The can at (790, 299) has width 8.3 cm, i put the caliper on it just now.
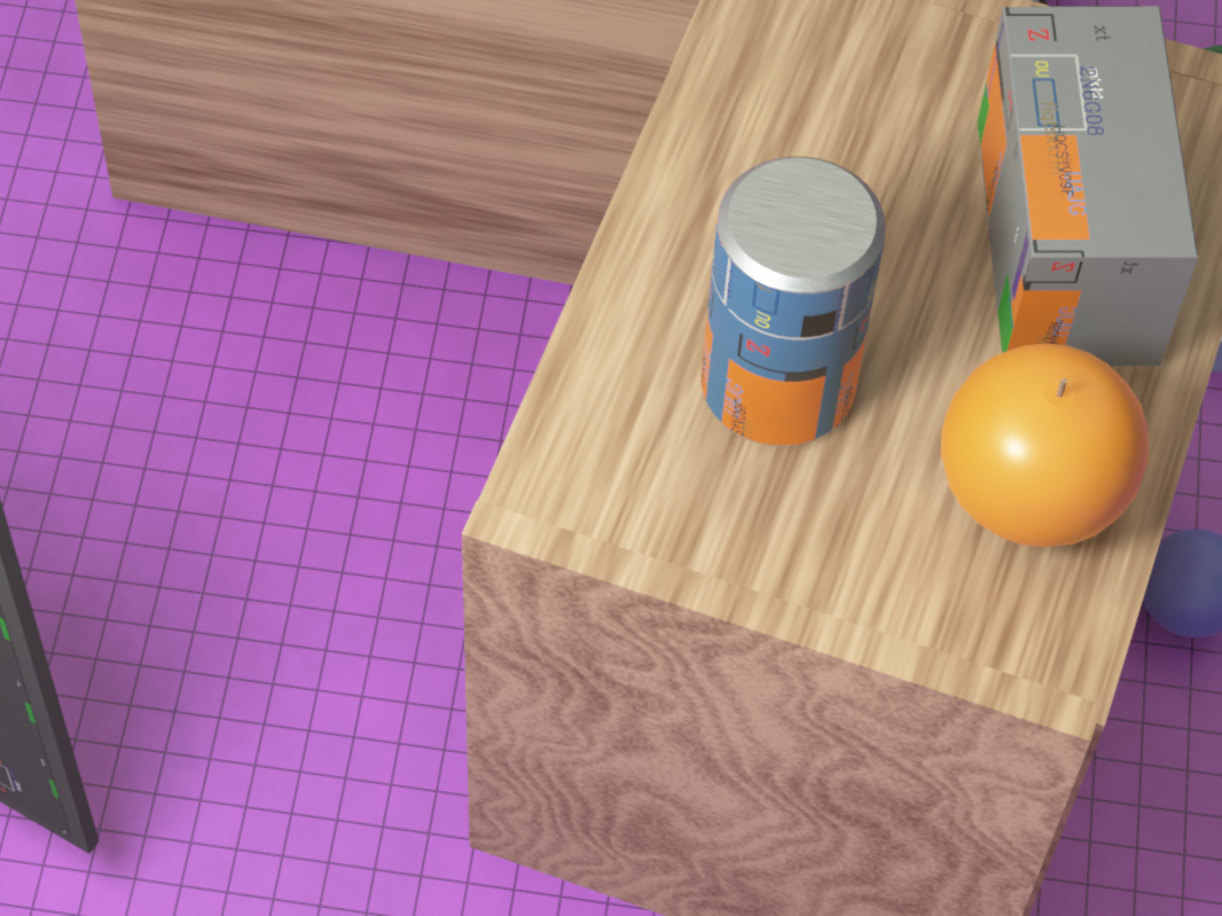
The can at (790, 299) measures 8.3 cm across.
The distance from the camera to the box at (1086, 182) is 155.7 cm.
